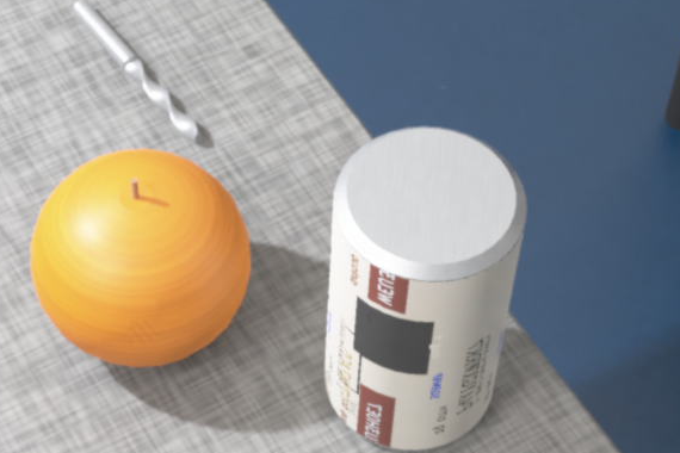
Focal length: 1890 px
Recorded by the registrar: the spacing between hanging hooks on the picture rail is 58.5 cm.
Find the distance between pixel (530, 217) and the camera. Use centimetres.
About 155.5 cm
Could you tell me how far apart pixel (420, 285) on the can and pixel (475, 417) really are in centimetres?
About 10.8 cm
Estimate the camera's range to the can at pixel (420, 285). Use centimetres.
About 63.1 cm
